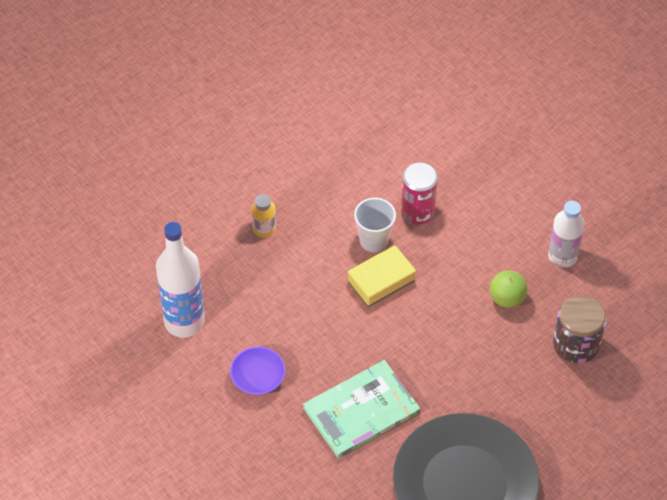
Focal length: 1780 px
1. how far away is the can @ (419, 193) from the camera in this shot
Roughly 3.36 m
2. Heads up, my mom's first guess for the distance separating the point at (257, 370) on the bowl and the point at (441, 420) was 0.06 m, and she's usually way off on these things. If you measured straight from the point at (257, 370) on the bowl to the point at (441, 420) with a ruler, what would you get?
Roughly 0.35 m
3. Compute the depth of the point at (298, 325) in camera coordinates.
Roughly 3.32 m
